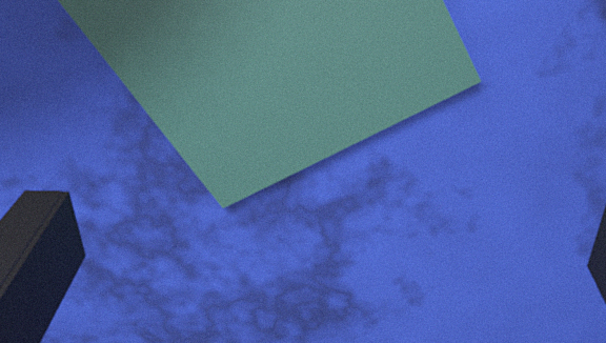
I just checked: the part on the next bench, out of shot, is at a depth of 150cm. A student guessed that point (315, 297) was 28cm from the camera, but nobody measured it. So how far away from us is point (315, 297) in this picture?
~22.9cm
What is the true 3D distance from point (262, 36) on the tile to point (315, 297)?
~10.1cm
